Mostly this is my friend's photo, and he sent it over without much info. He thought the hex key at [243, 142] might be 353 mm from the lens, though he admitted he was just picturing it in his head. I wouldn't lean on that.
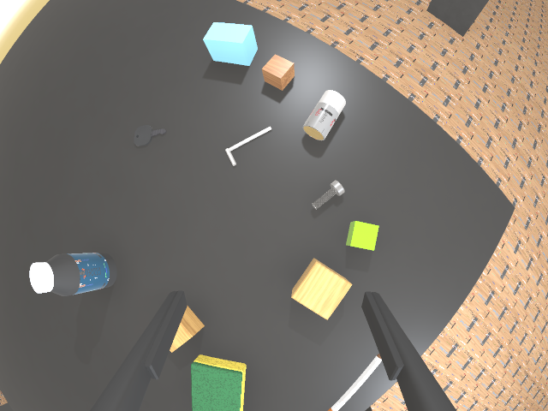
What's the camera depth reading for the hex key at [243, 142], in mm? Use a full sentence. Seen from the camera, the hex key at [243, 142] lies at a depth of 272 mm.
